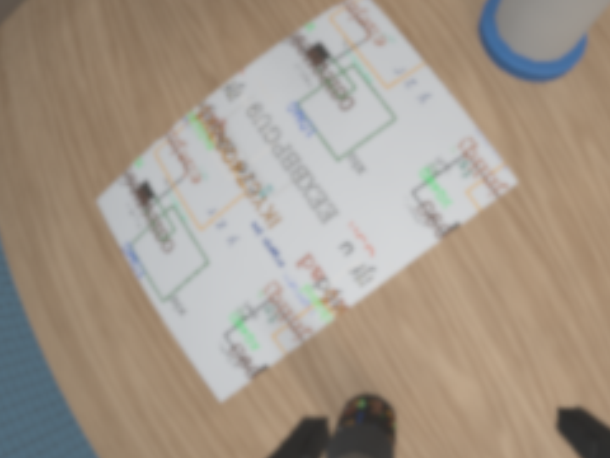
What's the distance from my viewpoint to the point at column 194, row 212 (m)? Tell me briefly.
Around 0.37 m.
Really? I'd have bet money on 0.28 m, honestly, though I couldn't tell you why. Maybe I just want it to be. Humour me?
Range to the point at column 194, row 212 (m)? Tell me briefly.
0.37 m.
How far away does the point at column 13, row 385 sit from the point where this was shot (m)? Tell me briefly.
0.58 m from the camera.
